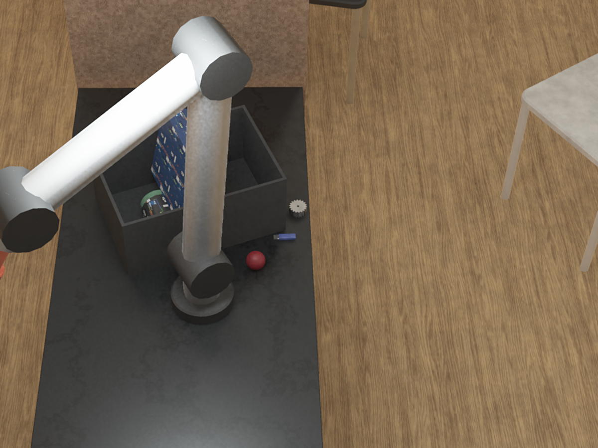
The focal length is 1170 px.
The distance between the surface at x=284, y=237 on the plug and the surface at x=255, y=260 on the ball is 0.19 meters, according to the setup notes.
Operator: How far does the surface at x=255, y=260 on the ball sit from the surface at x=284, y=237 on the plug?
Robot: 0.19 meters
